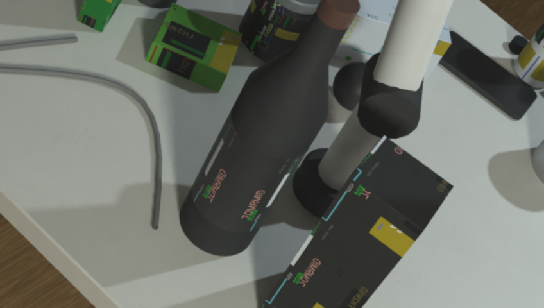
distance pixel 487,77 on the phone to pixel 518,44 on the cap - 9.3 centimeters
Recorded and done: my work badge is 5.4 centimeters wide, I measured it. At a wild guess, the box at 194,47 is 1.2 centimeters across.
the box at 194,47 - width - 8.5 centimeters
